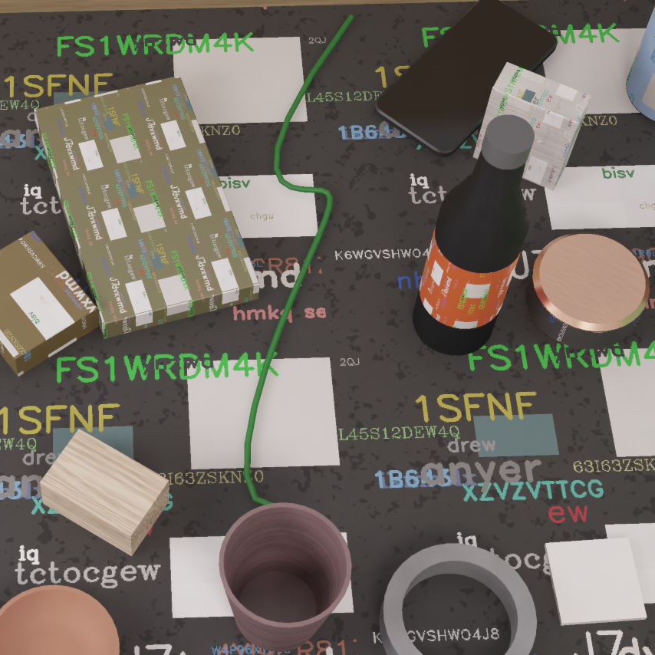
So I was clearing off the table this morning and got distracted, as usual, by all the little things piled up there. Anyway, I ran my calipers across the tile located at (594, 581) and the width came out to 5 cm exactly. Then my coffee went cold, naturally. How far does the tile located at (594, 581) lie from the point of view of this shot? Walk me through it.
True size ≈ 5.0 cm (as stated)
Opposite edges: (552, 584), (637, 578)
Size in pixels = √((637 − 552)² + (584 − 578)²) = 85 px
Focal length ≈ 1620 px
Distance from the camera = focal length × true size / size in pixels = 1620 × 5.0 / 85 = 95.3 cm
